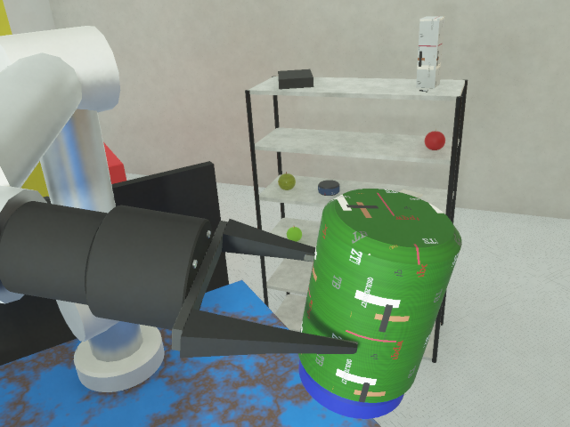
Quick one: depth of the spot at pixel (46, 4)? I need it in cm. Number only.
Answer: 371
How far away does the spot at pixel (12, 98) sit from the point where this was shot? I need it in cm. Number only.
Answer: 42
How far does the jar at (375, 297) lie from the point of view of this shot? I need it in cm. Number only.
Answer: 26
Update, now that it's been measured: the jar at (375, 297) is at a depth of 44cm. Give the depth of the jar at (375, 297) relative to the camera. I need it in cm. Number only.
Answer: 44
